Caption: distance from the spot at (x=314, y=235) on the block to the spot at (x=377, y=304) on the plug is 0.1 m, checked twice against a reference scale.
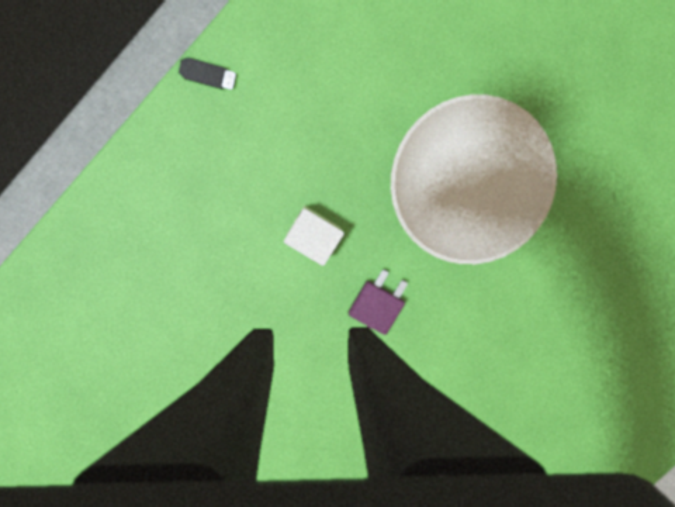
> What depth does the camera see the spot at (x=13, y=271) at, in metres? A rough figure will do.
0.47
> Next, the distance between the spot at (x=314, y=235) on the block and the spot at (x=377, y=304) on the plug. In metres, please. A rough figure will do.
0.1
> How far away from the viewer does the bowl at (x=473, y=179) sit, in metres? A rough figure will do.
0.48
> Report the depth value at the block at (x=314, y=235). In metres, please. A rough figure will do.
0.44
